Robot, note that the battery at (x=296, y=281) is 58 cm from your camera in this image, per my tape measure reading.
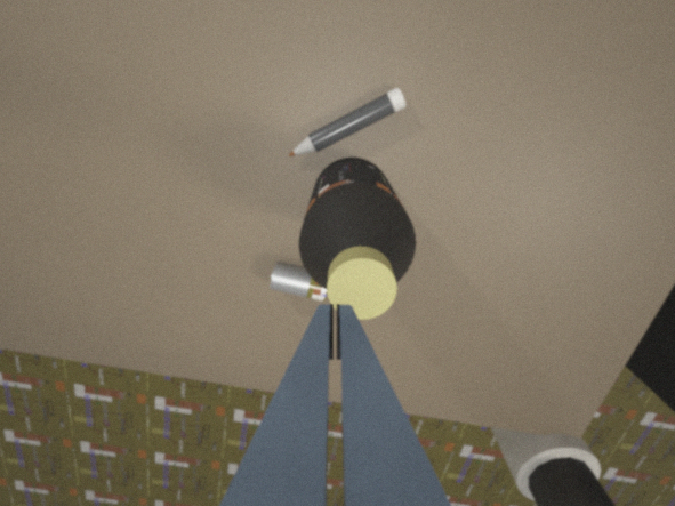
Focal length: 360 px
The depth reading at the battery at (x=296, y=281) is 58 cm.
